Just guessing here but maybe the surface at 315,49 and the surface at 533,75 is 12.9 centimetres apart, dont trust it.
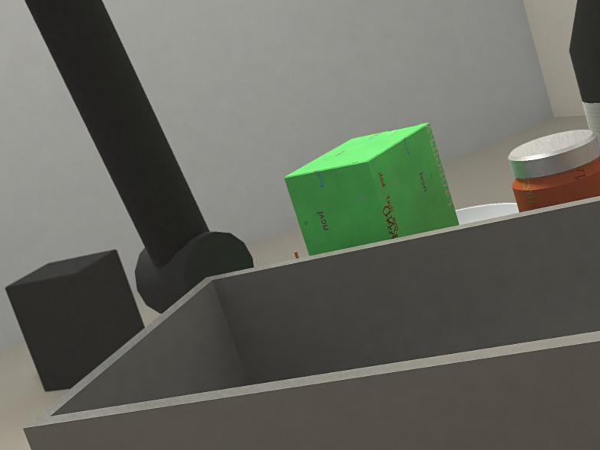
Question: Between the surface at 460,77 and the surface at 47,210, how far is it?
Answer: approximately 199.7 centimetres

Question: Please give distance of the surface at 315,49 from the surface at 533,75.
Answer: approximately 119 centimetres

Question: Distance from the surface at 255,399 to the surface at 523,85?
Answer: approximately 454.4 centimetres

